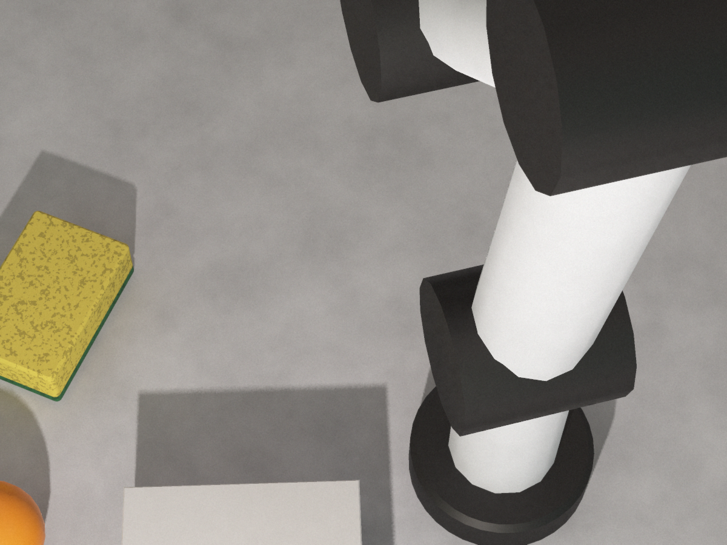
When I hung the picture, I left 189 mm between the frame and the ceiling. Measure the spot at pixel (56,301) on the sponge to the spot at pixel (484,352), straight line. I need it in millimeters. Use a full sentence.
Taking depth into account, the spot at pixel (56,301) on the sponge and the spot at pixel (484,352) are 349 mm apart.
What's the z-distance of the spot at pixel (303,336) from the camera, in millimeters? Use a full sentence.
The camera sees the spot at pixel (303,336) at a depth of 1110 mm.
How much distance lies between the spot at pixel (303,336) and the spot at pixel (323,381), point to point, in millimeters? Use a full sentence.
The Euclidean distance from the spot at pixel (303,336) to the spot at pixel (323,381) measures 37 mm.
